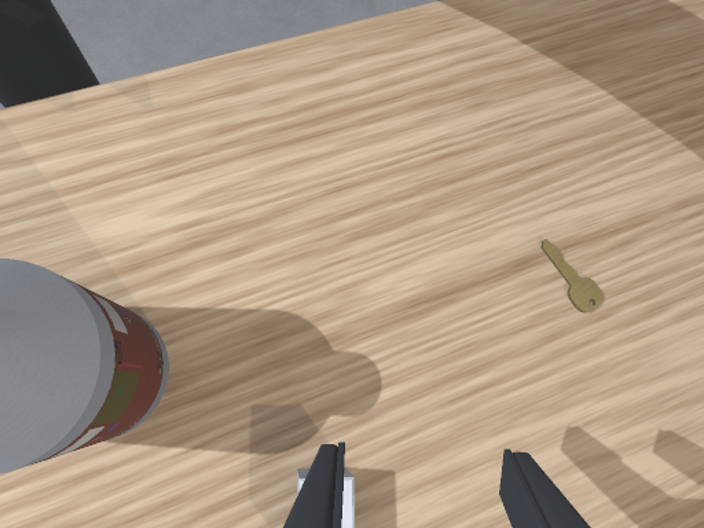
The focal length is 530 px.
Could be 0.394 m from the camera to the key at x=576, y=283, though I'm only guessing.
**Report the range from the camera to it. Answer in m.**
About 0.323 m

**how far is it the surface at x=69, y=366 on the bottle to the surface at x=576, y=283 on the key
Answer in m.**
About 0.275 m

